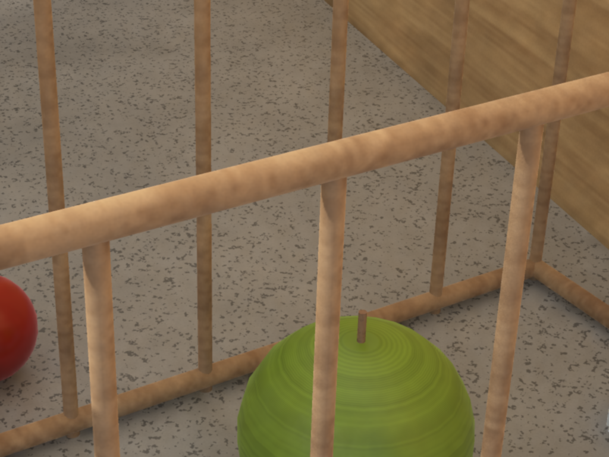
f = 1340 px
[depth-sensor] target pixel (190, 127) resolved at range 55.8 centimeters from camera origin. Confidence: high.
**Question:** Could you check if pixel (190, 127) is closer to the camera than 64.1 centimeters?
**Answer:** yes

